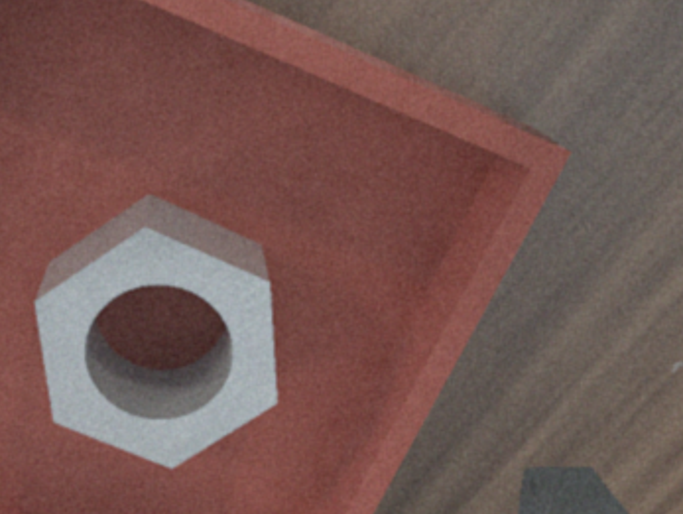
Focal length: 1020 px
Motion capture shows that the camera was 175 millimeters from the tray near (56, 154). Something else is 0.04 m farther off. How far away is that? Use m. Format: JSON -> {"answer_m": 0.215}
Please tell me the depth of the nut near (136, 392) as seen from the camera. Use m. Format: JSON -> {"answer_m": 0.179}
